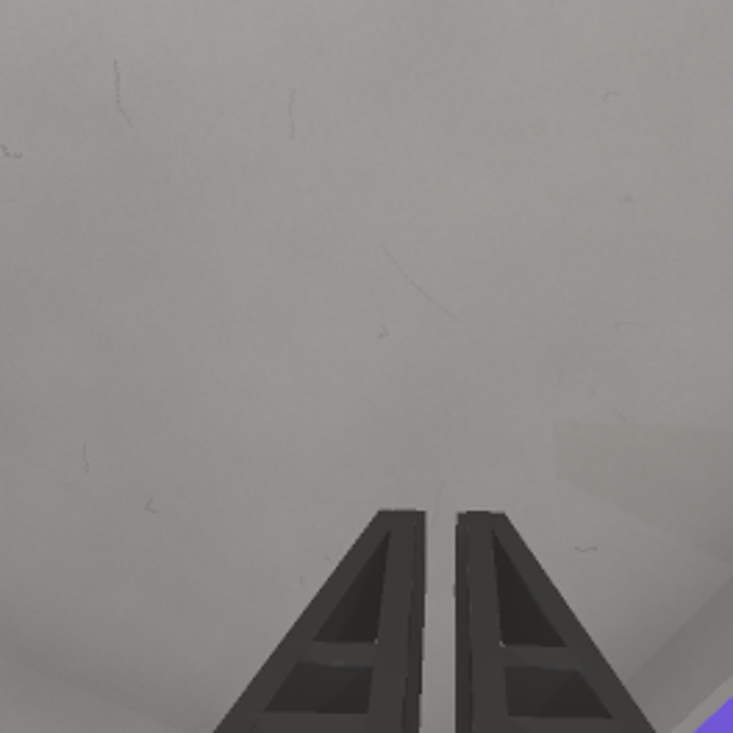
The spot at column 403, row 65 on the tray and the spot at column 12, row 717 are 14.2 centimetres apart.
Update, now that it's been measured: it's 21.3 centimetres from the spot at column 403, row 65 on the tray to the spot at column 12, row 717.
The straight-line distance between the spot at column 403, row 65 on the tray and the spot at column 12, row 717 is 21.3 centimetres.
